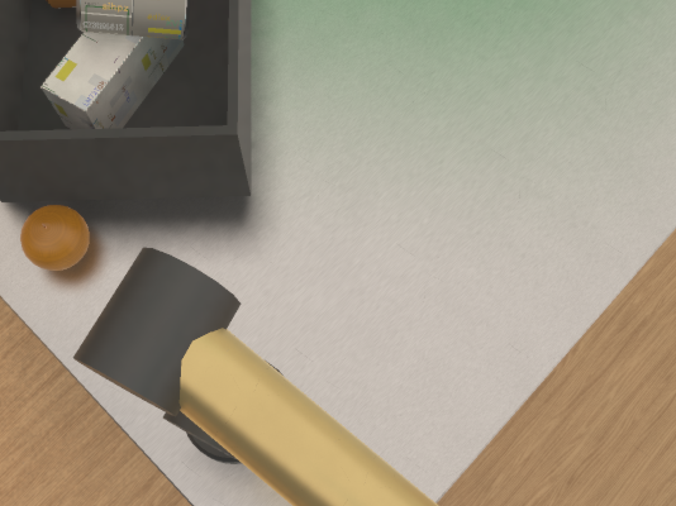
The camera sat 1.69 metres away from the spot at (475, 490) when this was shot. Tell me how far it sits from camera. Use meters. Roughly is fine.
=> 1.69 metres
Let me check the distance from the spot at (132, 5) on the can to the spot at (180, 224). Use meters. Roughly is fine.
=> about 0.26 metres
